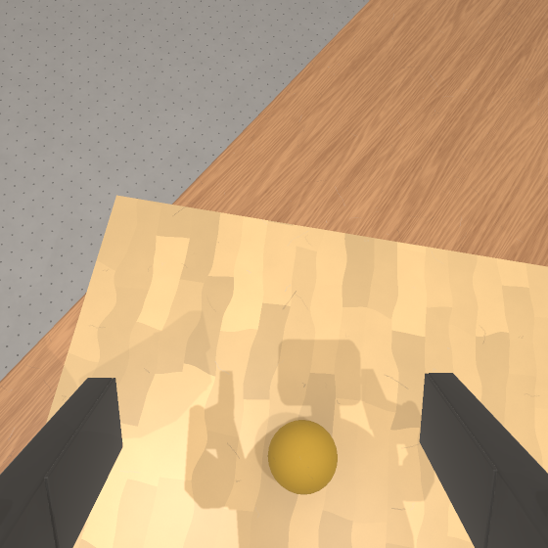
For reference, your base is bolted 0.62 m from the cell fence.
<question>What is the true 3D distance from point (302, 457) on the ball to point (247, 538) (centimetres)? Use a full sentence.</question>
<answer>A string stretched from point (302, 457) on the ball to point (247, 538) would measure 7.2 cm.</answer>
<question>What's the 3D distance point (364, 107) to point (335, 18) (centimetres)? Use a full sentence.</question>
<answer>A straight line from point (364, 107) to point (335, 18) would be 130.9 cm long.</answer>
